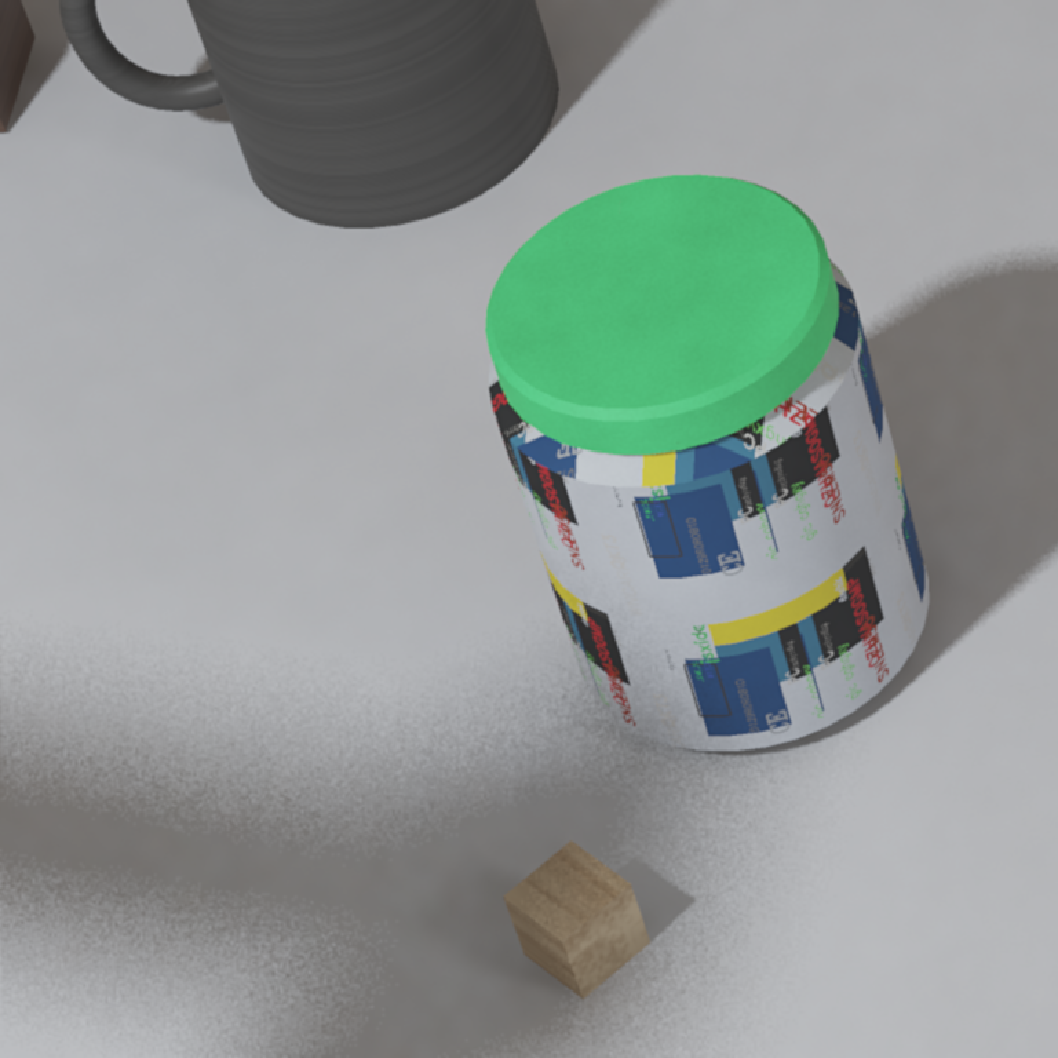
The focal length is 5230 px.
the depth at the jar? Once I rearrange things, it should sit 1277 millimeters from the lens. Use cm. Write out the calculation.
True size ≈ 13.9 cm
Edges: (628, 183), (777, 742)
Size in the image = √((777 − 628)² + (742 − 183)²) = 579 px
Distance from the camera = focal length × true size ÷ size in the image = 5230 × 13.9 ÷ 579 = 125.6 cm
